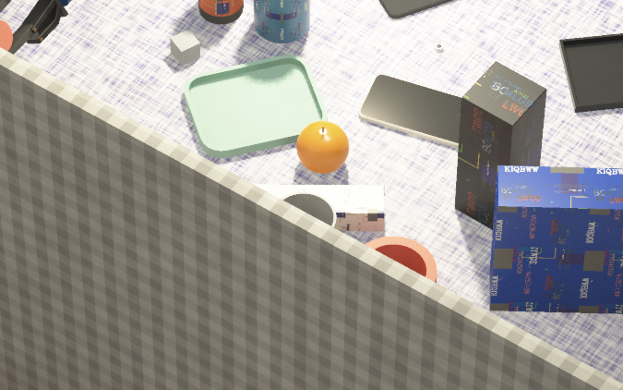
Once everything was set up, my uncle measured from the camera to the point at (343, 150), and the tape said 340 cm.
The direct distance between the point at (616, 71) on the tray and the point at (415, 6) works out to 21 cm.
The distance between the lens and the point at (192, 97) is 348 cm.
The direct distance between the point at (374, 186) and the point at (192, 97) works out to 22 cm.
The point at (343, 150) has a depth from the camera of 340 cm.
